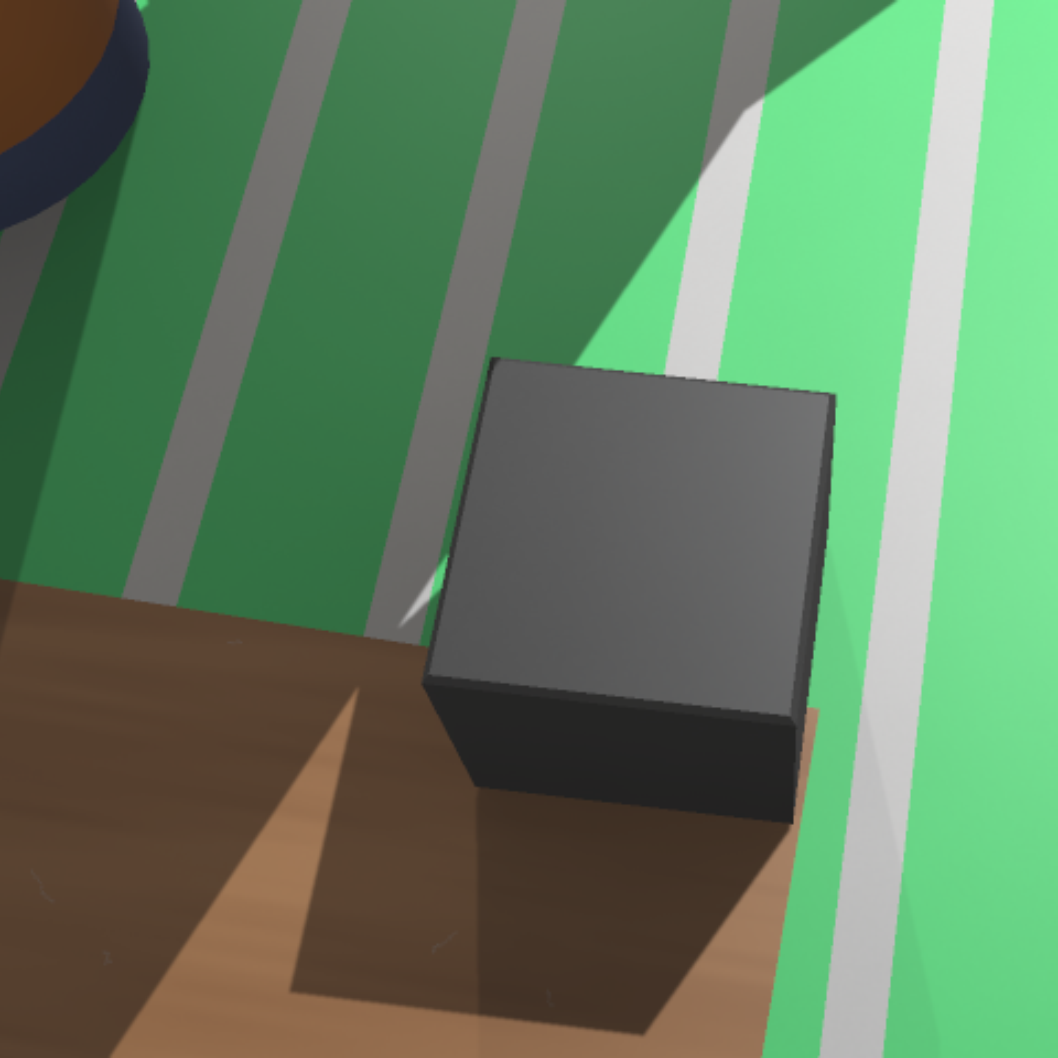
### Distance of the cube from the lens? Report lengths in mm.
Roughly 204 mm

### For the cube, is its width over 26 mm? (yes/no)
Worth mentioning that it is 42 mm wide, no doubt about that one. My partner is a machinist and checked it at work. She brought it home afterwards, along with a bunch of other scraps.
Yes

